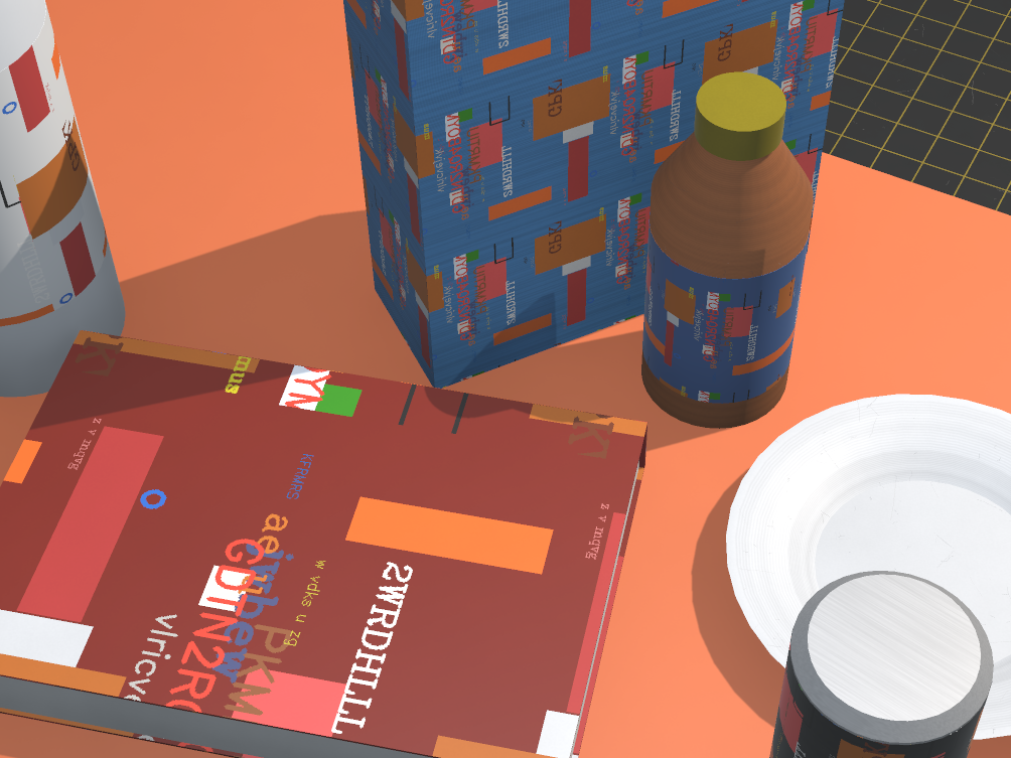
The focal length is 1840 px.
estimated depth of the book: 24.6 inches
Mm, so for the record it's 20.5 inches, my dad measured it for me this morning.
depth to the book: 20.5 inches
